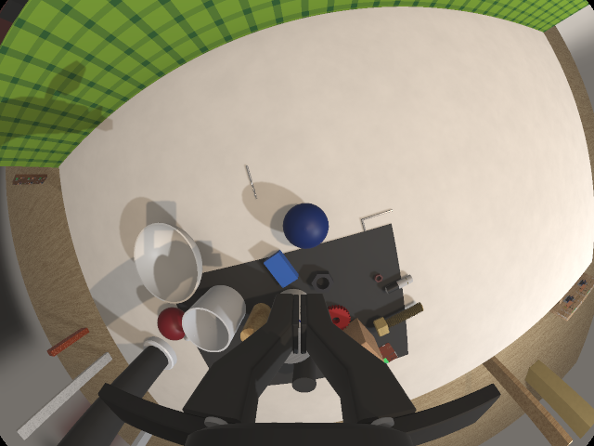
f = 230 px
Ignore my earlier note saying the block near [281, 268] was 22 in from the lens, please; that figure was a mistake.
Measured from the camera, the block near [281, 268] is 13.8 in away.
